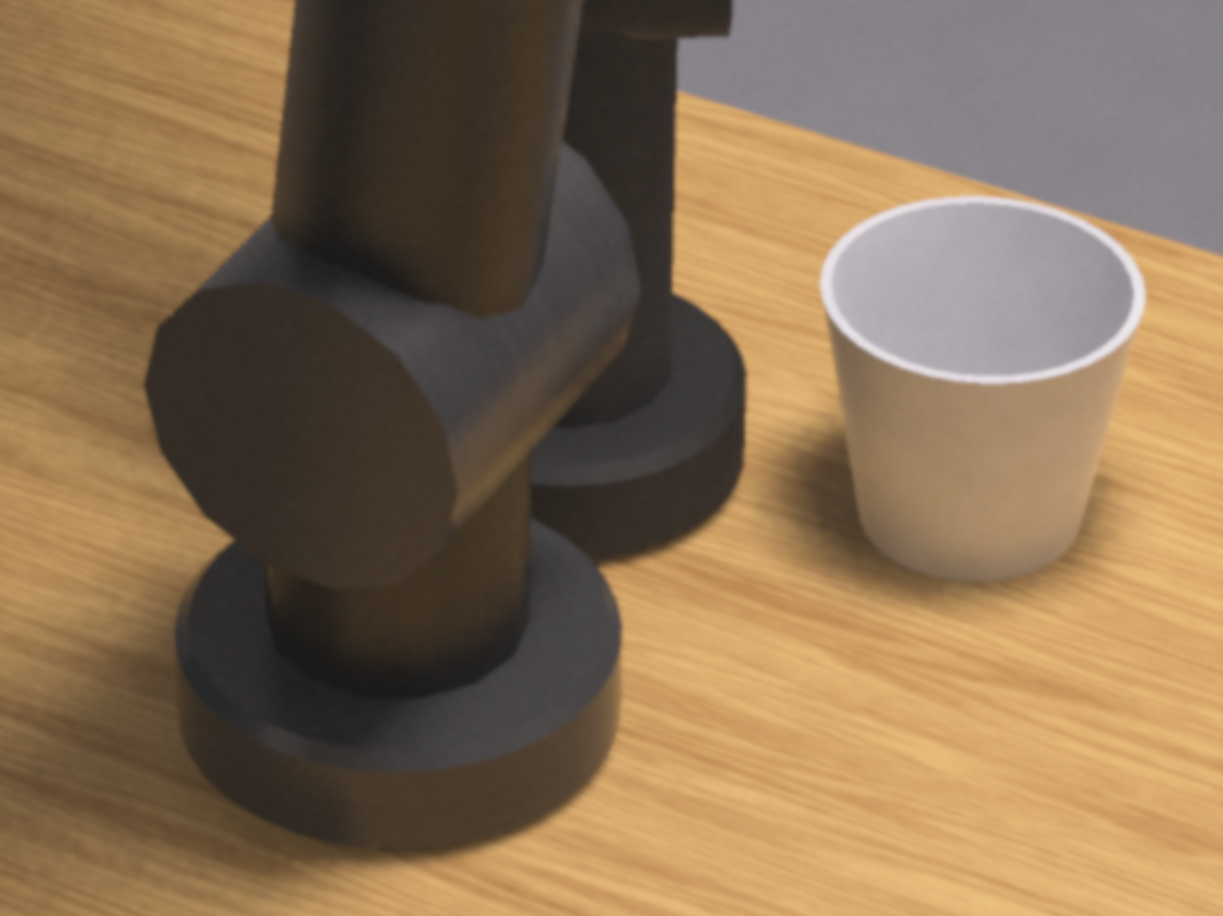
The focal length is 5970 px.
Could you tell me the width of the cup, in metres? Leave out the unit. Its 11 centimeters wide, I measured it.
0.11
